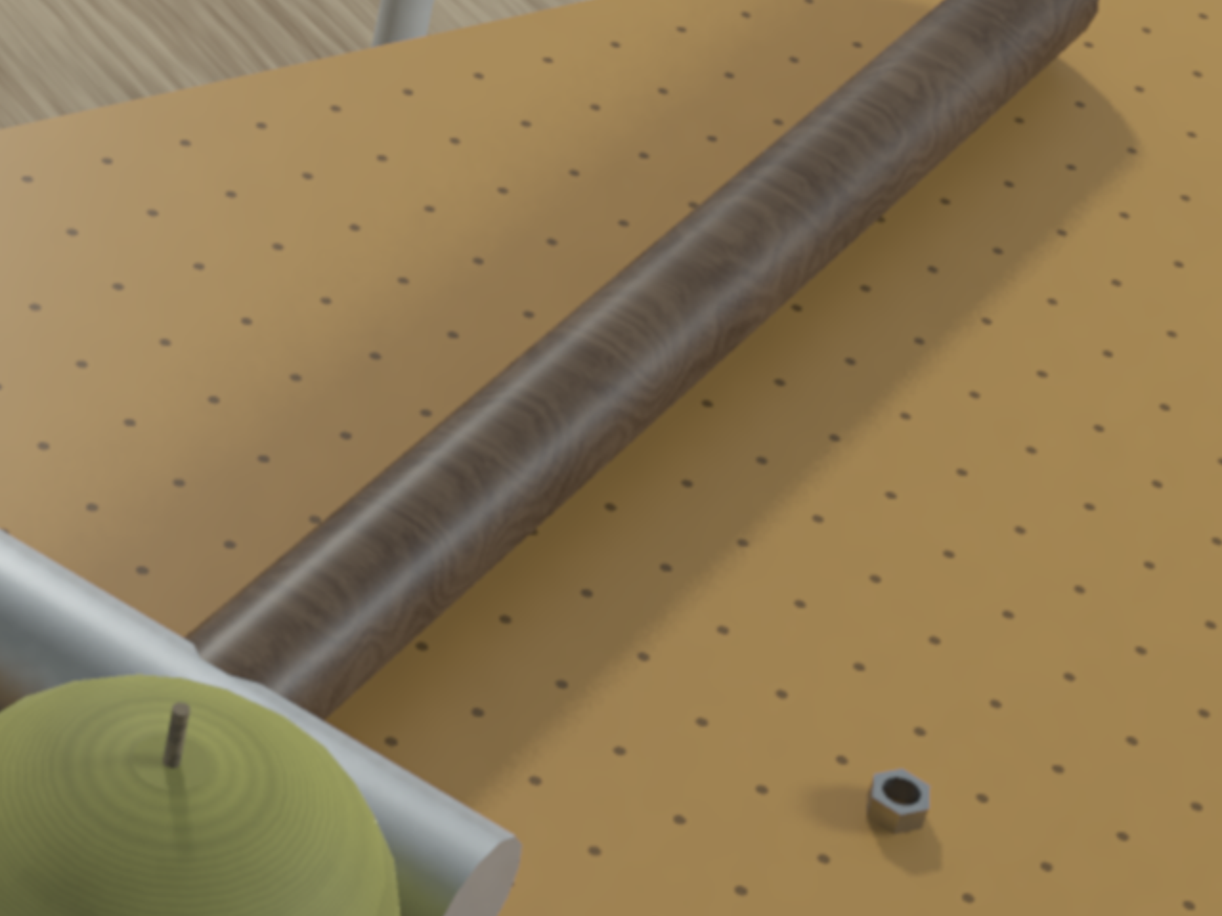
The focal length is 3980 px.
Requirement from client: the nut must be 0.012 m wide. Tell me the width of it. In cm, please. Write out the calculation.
Depth: about 66.2 cm
Opposite edges: (867, 801), (928, 801)
Span in the image = 928 - 867 = 61 px
Actual span = depth * span in the image / focal length = 66.2 * 61 / 3980 = 1.0 cm
